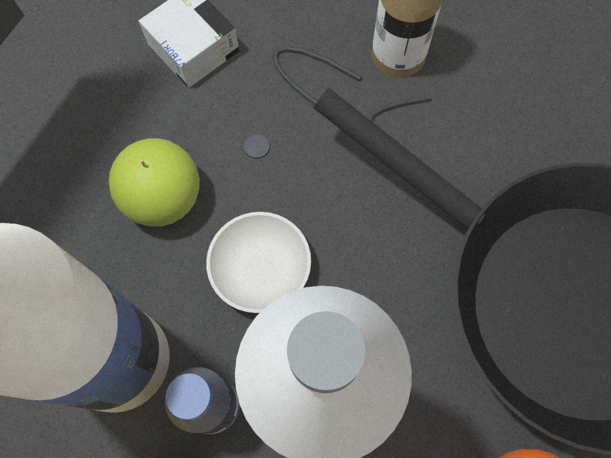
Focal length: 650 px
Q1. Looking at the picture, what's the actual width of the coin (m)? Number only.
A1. 0.024

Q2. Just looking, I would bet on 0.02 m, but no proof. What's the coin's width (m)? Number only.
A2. 0.024

